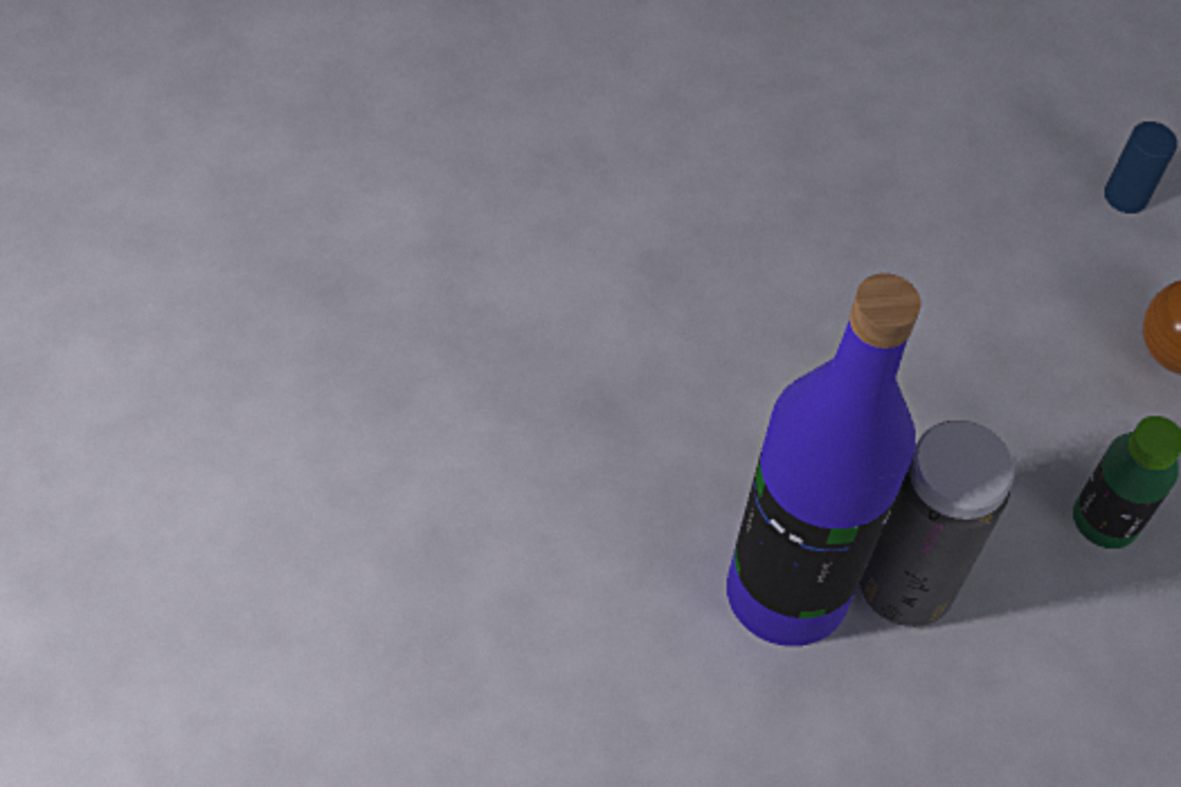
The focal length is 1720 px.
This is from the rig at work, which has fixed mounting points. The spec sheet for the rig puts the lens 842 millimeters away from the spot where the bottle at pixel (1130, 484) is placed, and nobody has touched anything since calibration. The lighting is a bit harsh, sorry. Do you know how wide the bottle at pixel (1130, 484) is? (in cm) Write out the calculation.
Depth ≈ 84.2 cm (given)
Edges: (1100, 460), (1161, 501)
Span in the image = √((1161 − 1100)² + (501 − 460)²) = 73 px
Actual span = depth × span in the image ÷ focal length = 84.2 × 73 ÷ 1720 = 3.6 cm
